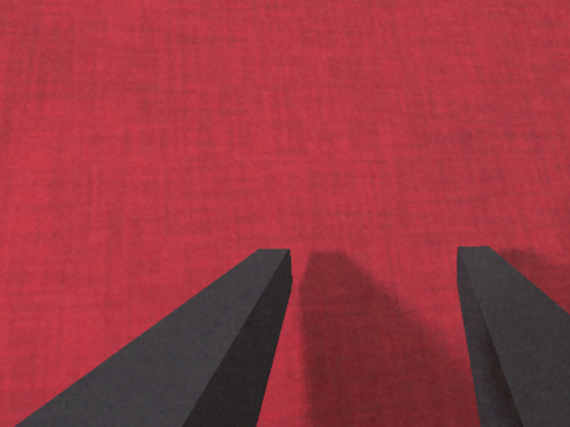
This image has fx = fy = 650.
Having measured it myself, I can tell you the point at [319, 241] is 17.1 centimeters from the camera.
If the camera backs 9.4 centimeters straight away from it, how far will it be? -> 26.5 centimeters
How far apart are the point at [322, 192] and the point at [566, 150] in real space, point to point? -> around 7.9 centimeters
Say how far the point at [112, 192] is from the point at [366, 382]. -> around 7.9 centimeters
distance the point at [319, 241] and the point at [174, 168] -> around 4.2 centimeters
